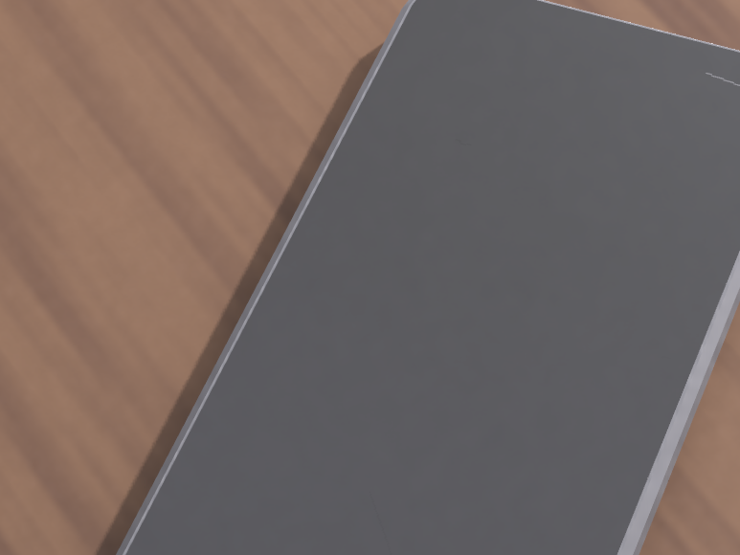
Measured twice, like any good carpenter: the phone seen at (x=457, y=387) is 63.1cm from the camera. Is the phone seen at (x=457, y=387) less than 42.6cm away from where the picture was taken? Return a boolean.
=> false
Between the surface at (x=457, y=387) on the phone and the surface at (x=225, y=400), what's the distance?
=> It comes to 4.7cm.
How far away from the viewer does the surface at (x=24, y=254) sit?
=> Depth: 67cm.
